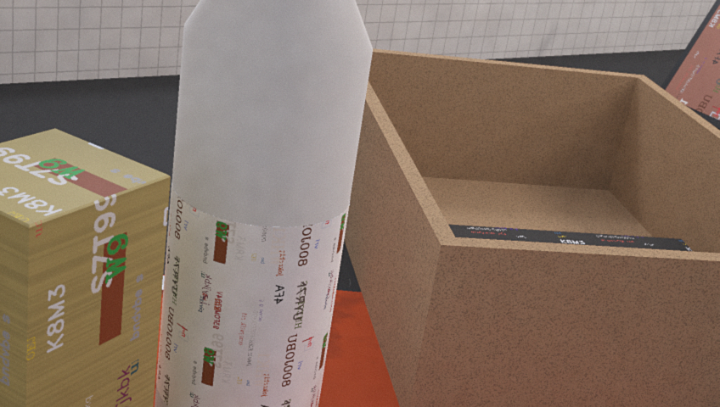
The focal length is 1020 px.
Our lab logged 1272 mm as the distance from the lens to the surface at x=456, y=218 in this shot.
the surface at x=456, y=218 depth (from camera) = 1272 mm
